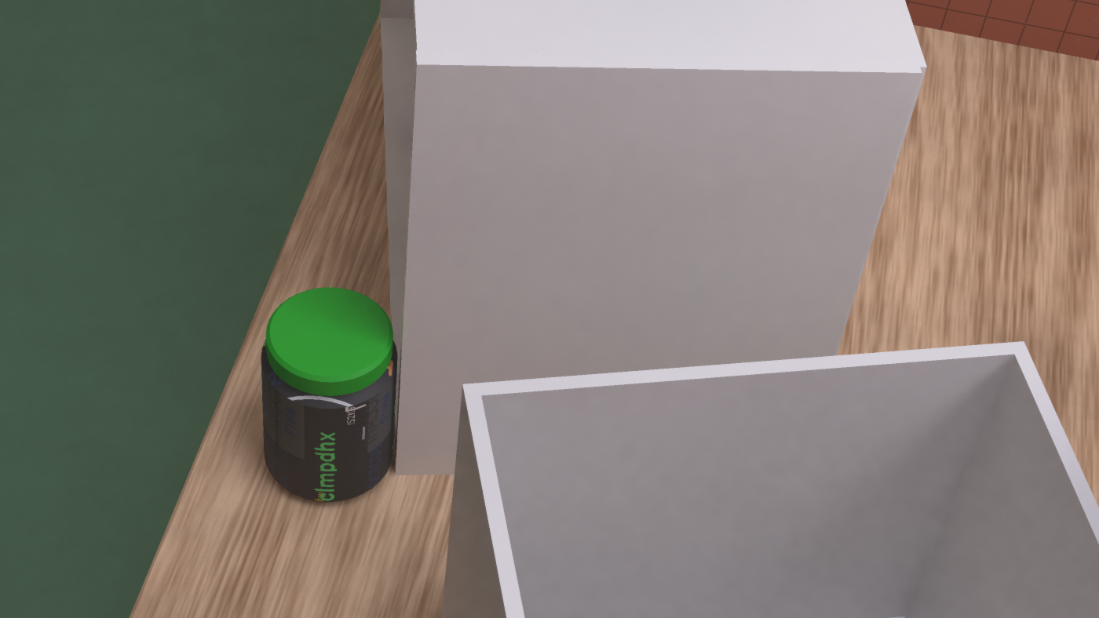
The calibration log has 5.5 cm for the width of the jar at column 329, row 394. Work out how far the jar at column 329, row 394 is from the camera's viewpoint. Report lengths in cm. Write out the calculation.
Real span ~ 5.5 cm (given)
Endpoints: (262, 394), (395, 394)
Apparent span = 395 - 262 = 133 px
Focal length ~ 1890 px
Depth = focal length * real span / apparent span = 1890 * 5.5 / 133 = 78.2 cm
